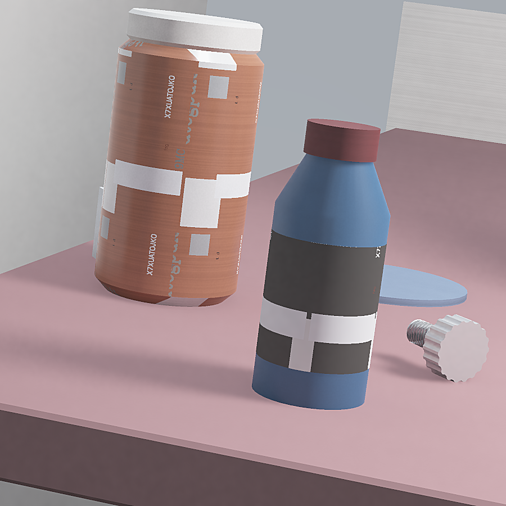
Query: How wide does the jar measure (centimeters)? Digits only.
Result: 7.3
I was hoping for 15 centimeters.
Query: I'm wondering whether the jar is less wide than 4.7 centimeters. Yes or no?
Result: No.
